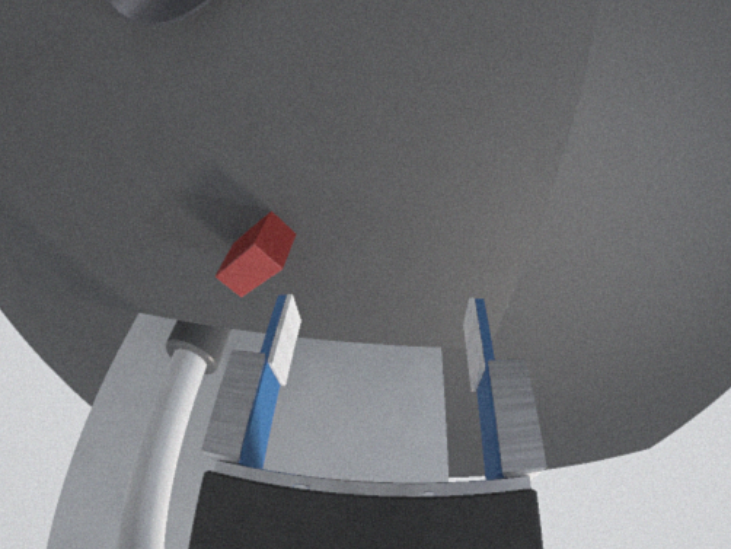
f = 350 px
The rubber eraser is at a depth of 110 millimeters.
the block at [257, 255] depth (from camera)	272 millimeters
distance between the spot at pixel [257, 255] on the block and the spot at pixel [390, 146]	136 millimeters
